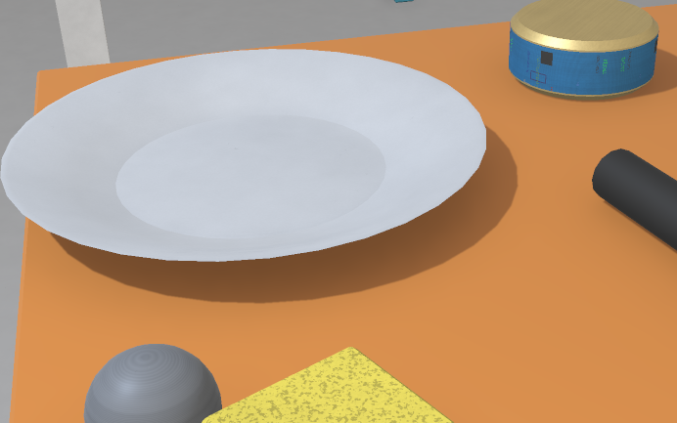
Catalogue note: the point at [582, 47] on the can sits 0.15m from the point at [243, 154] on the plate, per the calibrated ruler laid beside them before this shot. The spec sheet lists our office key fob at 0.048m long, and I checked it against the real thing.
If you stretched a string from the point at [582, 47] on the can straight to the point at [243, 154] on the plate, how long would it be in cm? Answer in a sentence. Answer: In the real scene, the point at [582, 47] on the can and the point at [243, 154] on the plate are separated by 15 cm, point to point.
